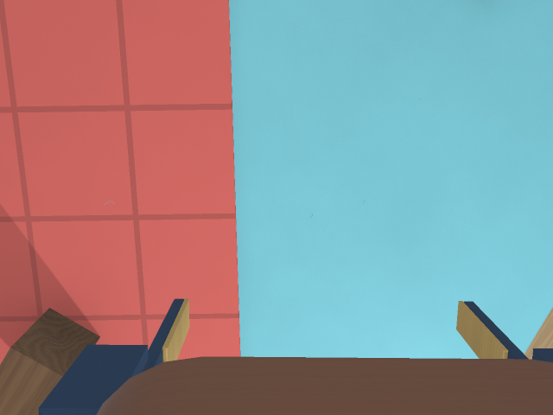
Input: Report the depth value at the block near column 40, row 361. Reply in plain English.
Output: I'd estimate 22.8cm.
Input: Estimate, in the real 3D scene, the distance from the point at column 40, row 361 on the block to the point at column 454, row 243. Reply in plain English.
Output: They're about 19.4cm apart.
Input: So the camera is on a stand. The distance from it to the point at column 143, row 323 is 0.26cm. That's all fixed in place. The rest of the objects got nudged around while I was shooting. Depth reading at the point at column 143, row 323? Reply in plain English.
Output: 0.26cm can't be right. It looks like about 26.7cm.
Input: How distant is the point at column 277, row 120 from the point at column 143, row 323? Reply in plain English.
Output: approx 12cm
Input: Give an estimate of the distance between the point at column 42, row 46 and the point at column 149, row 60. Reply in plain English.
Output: Roughly 4.7cm.
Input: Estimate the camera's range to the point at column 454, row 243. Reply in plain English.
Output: Roughly 25.9cm.
